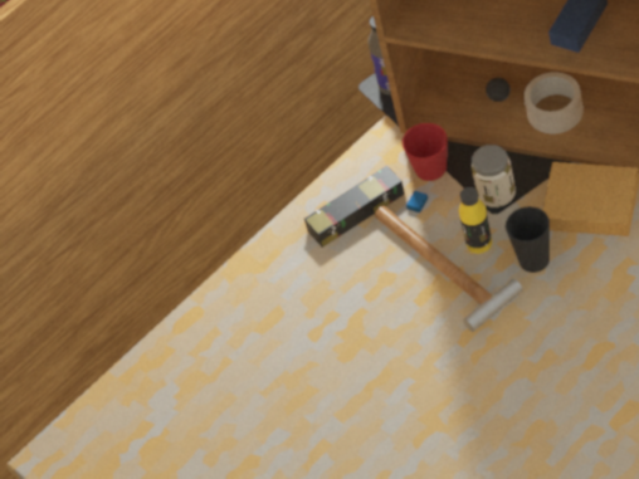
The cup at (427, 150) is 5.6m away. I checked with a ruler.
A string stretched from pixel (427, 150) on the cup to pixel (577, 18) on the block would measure 0.4m.
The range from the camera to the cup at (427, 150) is 5.6m.
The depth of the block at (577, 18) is 5.4m.
